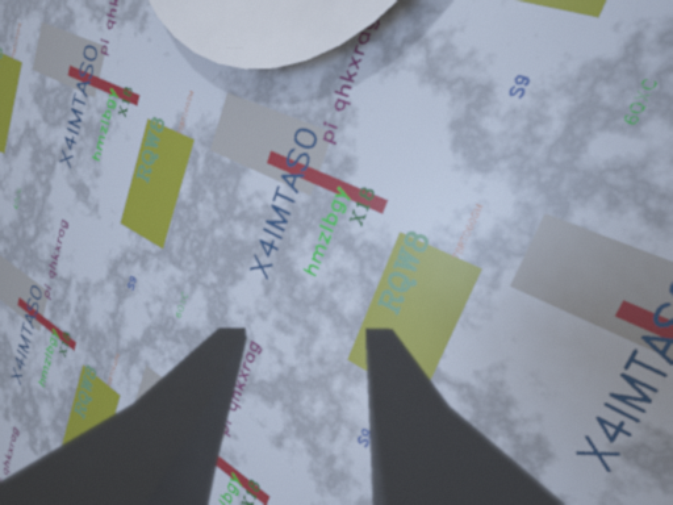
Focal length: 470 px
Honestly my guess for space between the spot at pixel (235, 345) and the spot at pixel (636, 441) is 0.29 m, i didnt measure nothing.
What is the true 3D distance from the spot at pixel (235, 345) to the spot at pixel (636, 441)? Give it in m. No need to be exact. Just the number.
0.22
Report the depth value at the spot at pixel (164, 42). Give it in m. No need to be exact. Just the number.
0.34
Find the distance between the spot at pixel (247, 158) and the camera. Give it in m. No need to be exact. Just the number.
0.32
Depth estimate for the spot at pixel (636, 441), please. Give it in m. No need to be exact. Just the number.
0.22
